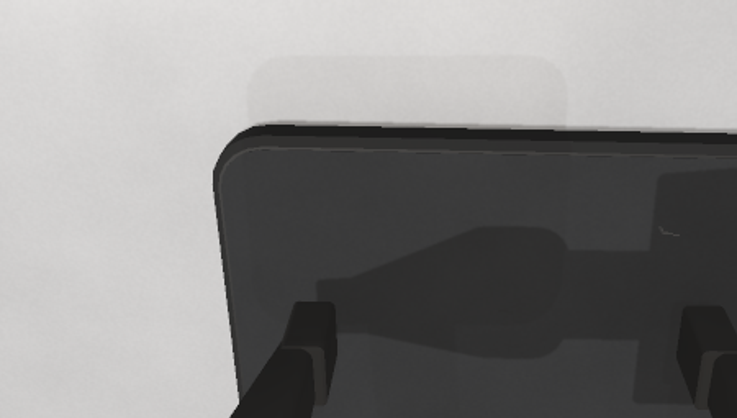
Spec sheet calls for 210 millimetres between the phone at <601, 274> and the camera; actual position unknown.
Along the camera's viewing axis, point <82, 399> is 193 millimetres out.
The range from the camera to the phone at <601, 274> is 155 millimetres.
